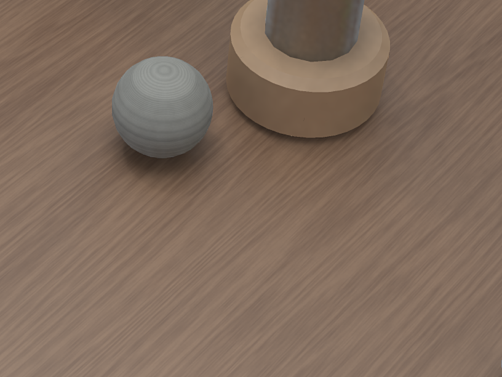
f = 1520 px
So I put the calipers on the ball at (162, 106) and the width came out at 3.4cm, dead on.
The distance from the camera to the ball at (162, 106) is 50.2cm.
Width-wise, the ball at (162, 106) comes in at 3.4cm.
